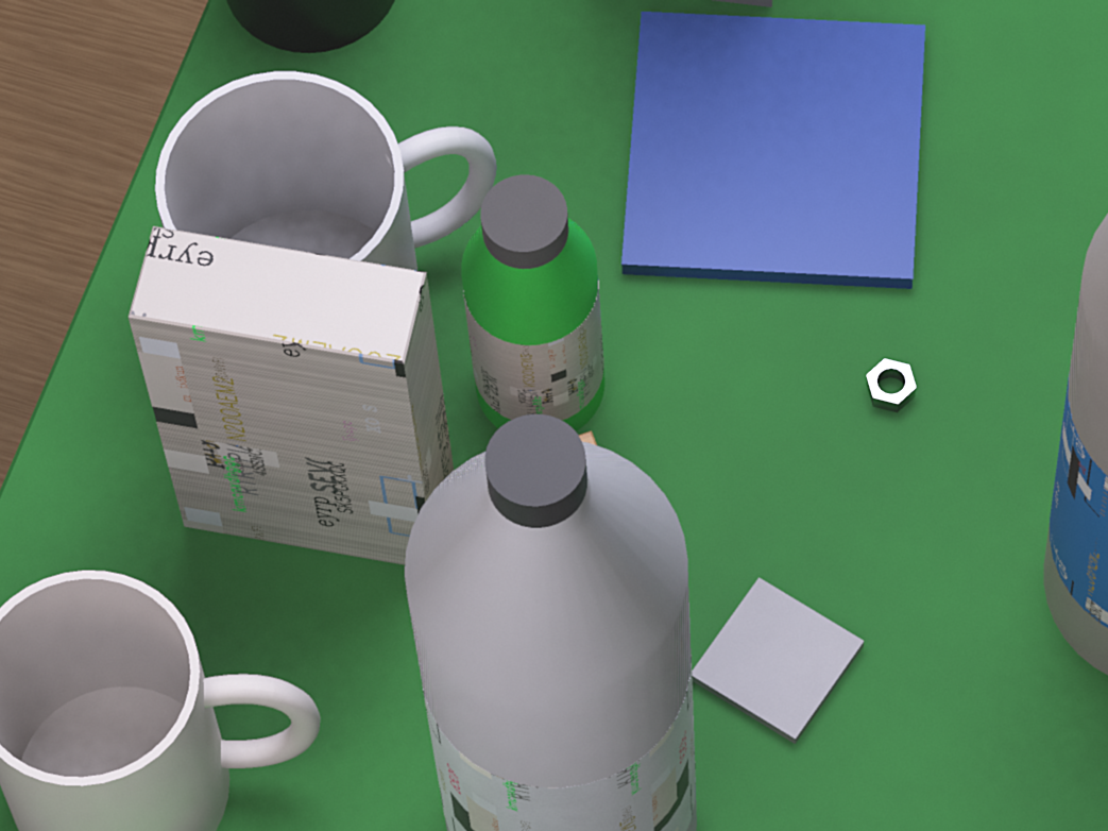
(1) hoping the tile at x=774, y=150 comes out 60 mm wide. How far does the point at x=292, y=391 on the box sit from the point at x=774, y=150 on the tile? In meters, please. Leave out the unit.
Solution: 0.26
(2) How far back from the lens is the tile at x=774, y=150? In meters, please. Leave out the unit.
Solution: 1.81
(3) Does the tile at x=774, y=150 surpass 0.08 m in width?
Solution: Yes.
